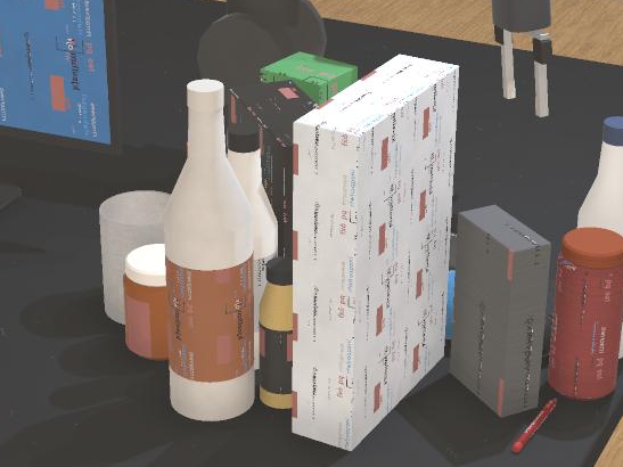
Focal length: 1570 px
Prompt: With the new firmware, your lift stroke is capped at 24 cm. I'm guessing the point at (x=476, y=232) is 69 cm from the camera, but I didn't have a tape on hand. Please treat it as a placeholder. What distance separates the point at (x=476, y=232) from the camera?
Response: 137 cm

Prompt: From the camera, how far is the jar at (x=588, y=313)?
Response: 137 cm

